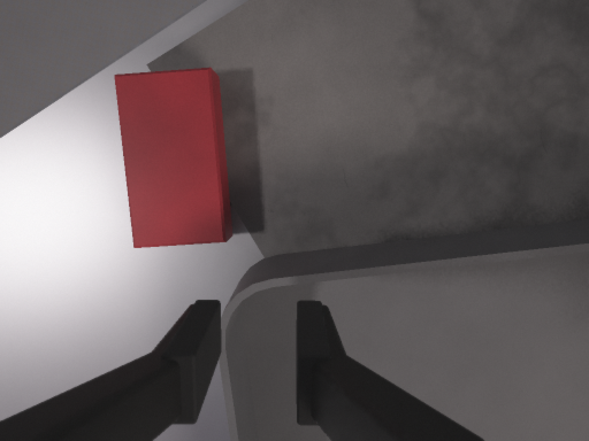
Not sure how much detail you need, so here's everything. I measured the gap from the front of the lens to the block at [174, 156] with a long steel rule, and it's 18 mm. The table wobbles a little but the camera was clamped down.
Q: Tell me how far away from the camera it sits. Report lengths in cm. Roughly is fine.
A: It looks closer to 18 cm, so I'd double-check that 18 mm.
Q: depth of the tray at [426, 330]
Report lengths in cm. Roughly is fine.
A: 21 cm
